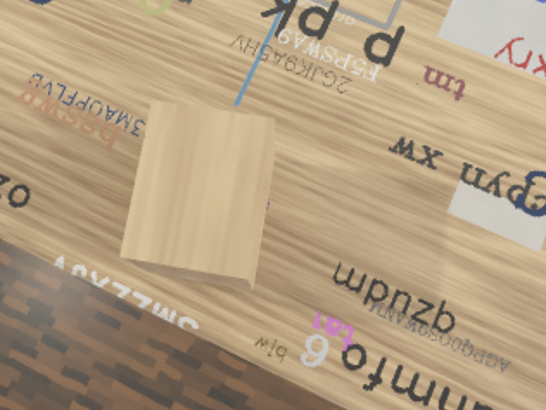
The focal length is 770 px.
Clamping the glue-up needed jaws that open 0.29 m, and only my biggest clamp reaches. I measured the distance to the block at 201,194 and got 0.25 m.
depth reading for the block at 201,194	0.25 m
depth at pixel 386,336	0.3 m
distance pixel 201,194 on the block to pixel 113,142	0.08 m
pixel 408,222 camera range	0.31 m
